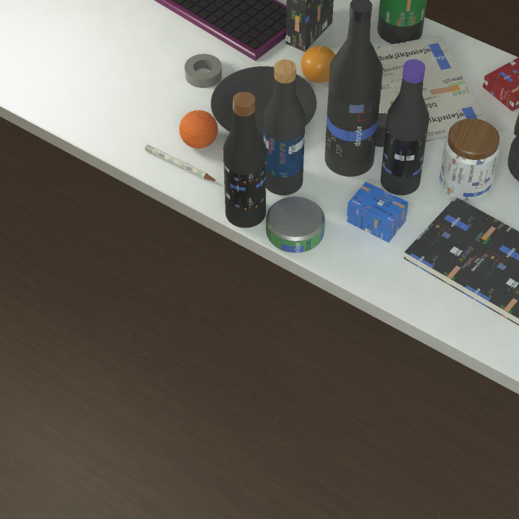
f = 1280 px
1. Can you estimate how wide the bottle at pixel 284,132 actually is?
0.06 meters
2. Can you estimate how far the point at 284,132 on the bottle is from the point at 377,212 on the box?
0.18 meters
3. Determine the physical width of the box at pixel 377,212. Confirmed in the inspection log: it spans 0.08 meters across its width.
0.08 meters
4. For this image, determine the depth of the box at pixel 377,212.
1.74 meters
